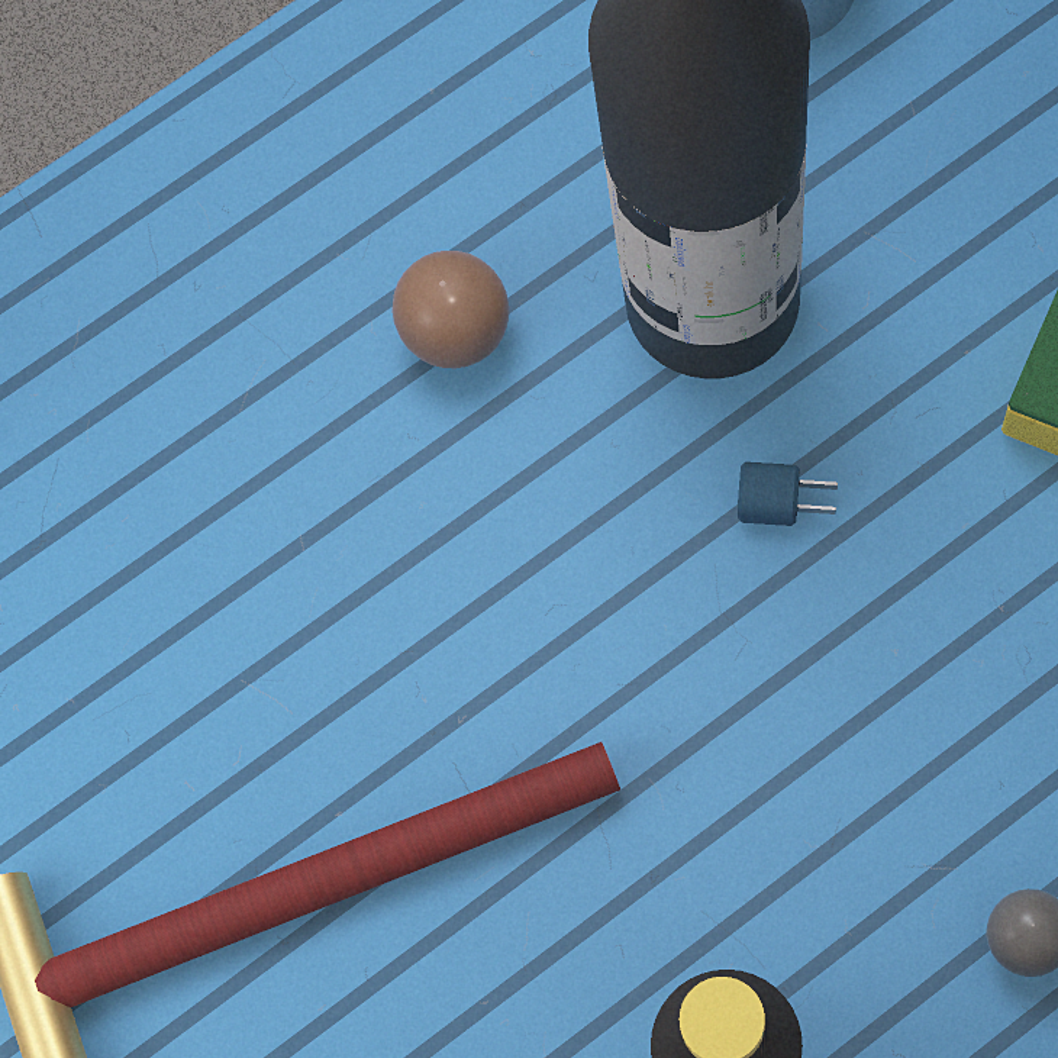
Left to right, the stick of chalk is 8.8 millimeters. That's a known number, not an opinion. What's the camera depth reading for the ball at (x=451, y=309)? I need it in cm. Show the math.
Actual span: about 5.5 cm
Edge pixels: (393, 309), (509, 309)
Apparent span = 509 - 393 = 116 px
Focal length: about 2100 px
Depth = focal length * actual span / apparent span = 2100 * 5.5 / 116 = 99.6 cm
